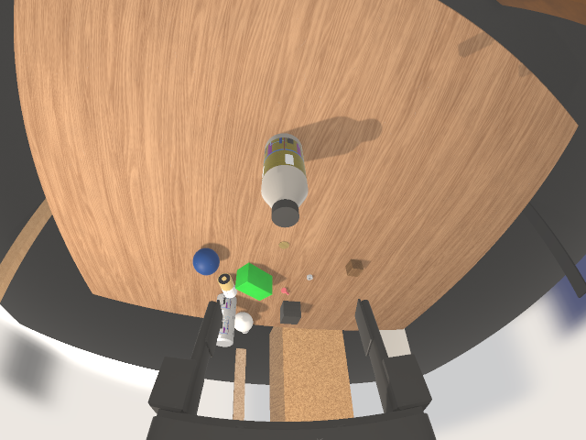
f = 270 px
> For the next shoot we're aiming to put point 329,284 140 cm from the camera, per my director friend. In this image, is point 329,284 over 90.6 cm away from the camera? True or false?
false
